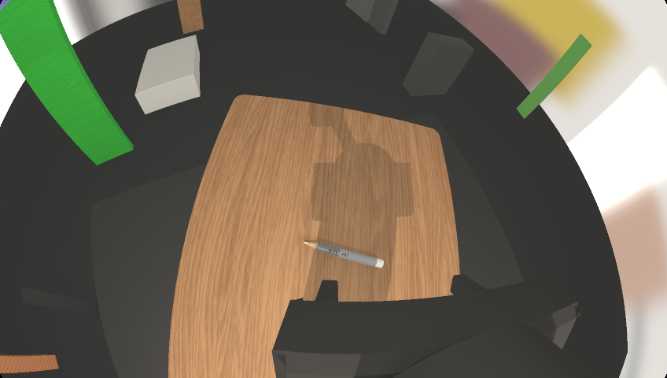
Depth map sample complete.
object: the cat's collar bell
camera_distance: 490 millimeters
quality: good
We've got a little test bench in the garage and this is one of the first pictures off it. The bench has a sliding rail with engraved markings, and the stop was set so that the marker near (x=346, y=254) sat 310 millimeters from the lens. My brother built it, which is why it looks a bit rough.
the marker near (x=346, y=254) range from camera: 310 millimeters.
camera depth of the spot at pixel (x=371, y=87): 1892 millimeters.
